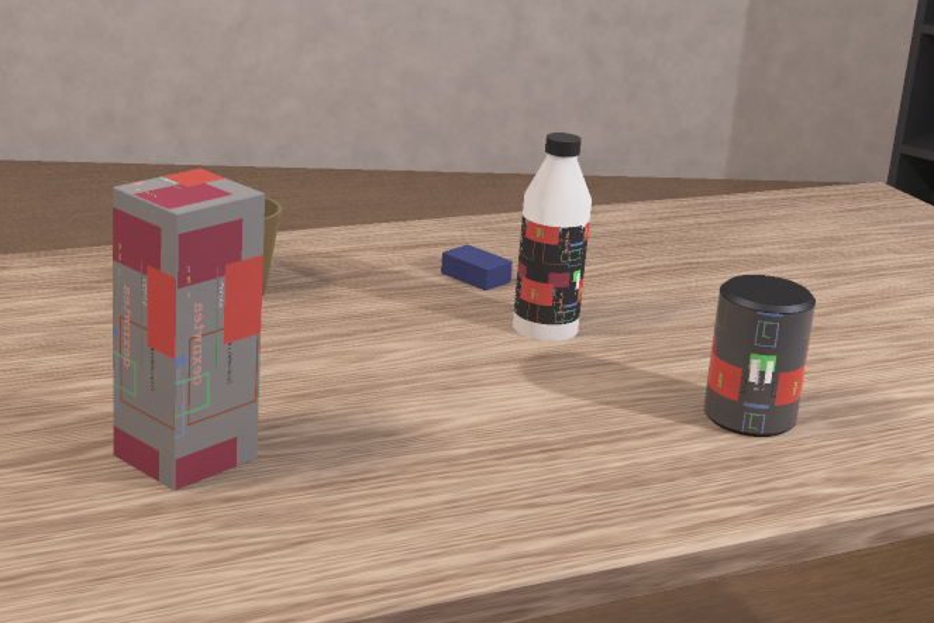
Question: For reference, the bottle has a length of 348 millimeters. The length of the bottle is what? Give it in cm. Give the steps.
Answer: True size = 34.8 cm, as given
No estimate is needed, so the answer is 34.8 cm.
